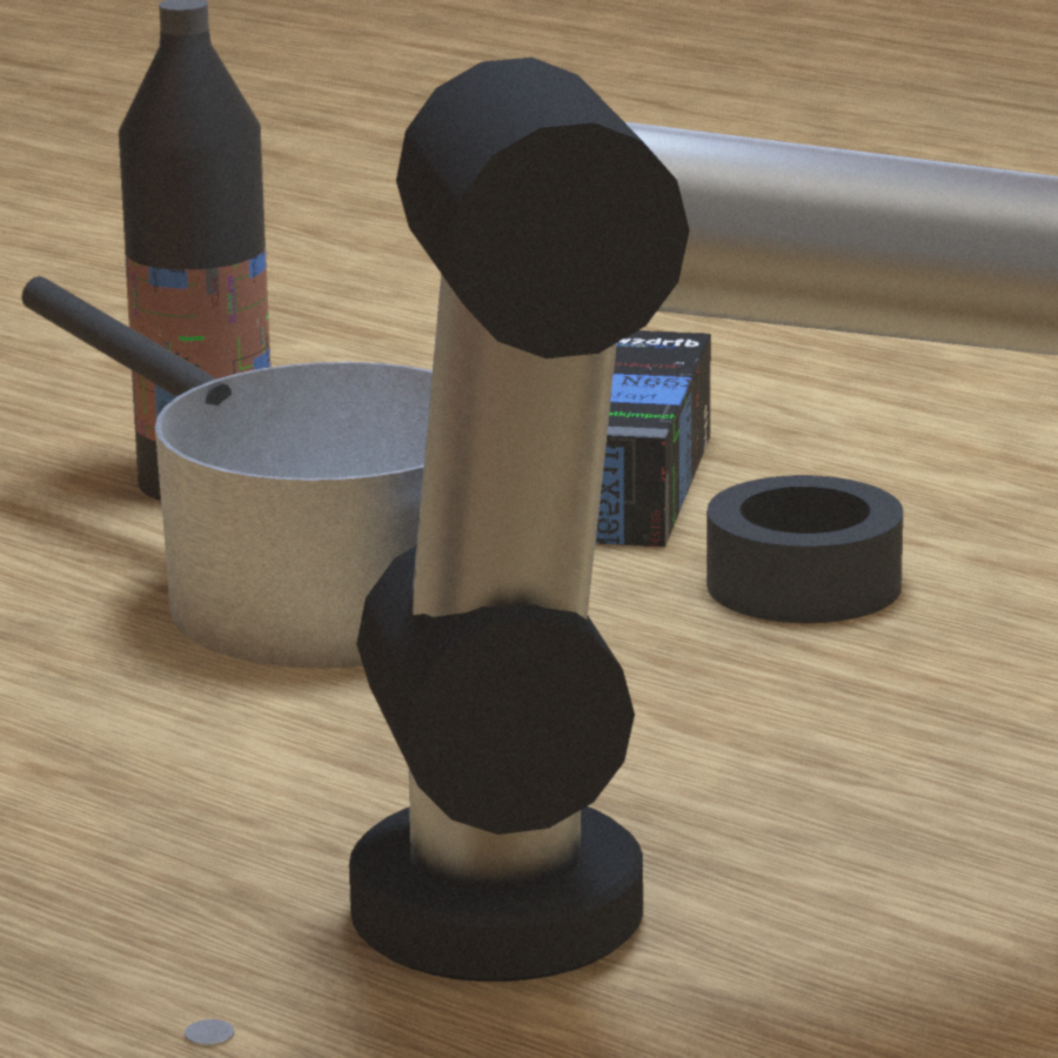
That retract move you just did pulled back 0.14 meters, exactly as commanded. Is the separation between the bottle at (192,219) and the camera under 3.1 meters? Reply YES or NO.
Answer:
YES
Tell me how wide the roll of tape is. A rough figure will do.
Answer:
About 0.1 meters
